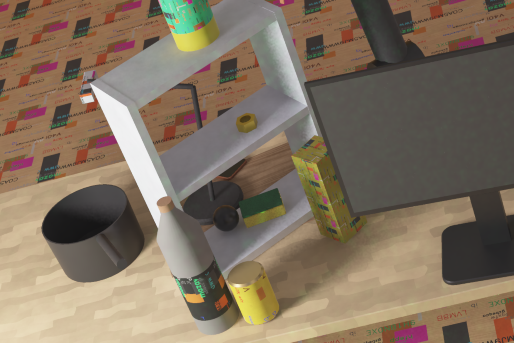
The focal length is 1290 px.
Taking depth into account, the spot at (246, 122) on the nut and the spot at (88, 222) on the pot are 1.8ft apart.
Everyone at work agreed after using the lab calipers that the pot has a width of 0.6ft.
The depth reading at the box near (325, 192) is 8ft.
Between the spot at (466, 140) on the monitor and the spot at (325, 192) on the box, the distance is 1.1ft.
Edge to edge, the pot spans 0.6ft.
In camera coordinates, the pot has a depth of 9.2ft.
